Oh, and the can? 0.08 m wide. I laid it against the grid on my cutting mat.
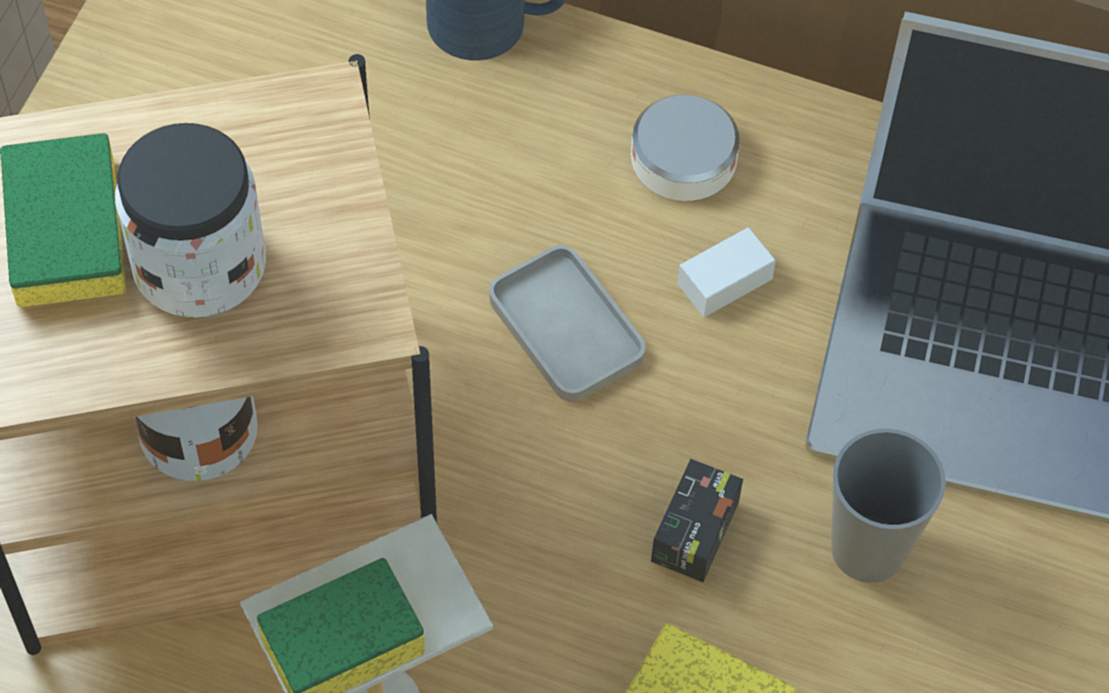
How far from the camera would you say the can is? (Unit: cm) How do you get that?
Actual size ≈ 8.0 cm (as stated)
Edges: (631, 141), (737, 154)
Size in the image = √((737 - 631)² + (154 - 141)²) = 107 px
Focal length ≈ 2510 px
Distance = focal length · actual size / size in the image = 2510 · 8.0 / 107 = 187.7 cm
